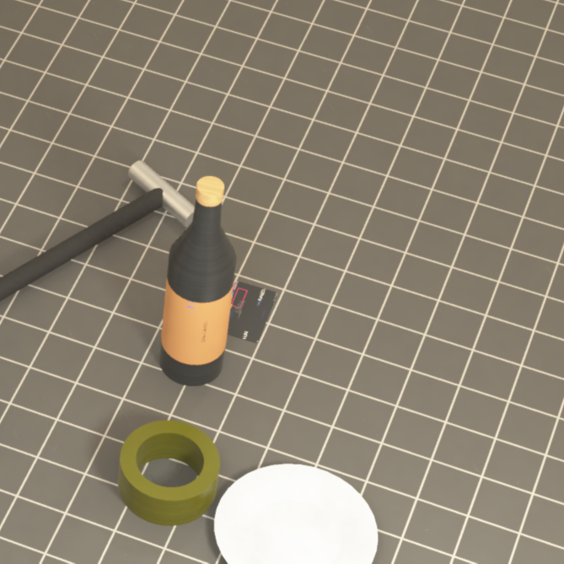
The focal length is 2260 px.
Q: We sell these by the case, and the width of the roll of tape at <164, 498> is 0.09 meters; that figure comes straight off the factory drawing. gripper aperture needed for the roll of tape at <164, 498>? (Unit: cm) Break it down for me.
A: Actual span ≈ 9.0 cm (your figure)
So the width is 9.0 cm.
